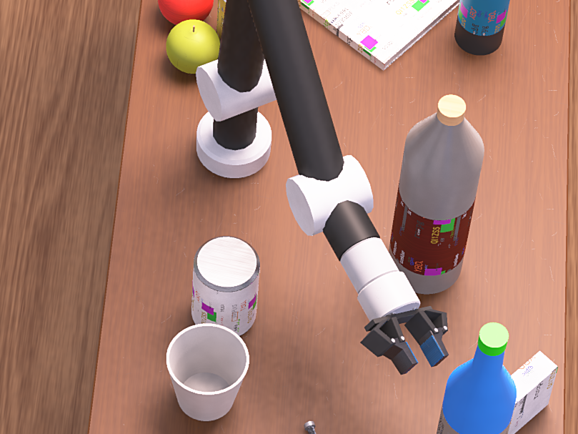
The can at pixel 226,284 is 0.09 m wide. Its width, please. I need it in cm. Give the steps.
Real size = 9.0 cm (given)
Answer: 9.0 cm
